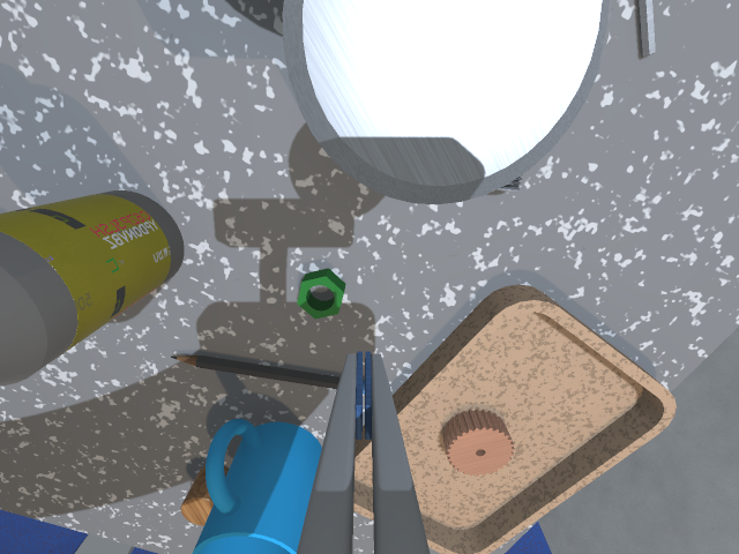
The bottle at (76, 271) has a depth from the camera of 13.3 centimetres.
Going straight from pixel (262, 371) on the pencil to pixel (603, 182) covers 23.7 centimetres.
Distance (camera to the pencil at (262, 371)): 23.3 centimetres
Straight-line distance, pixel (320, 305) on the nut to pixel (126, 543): 32 centimetres.
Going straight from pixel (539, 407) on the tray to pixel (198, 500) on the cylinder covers 26 centimetres.
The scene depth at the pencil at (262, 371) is 23.3 centimetres.
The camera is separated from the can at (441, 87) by 5.5 centimetres.
